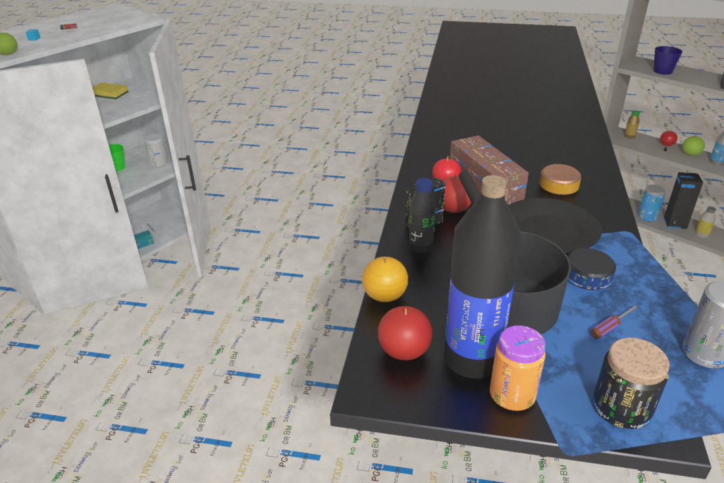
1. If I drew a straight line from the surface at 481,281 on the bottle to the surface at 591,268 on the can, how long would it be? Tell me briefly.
Straight line: 13.9 inches.
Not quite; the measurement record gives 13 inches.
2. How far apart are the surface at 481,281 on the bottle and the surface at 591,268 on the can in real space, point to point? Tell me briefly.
13 inches
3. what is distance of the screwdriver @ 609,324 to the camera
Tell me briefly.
It's 36 inches away.
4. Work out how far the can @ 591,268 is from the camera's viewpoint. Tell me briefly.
39.4 inches.
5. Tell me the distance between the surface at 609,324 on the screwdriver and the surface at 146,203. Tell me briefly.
78.9 inches
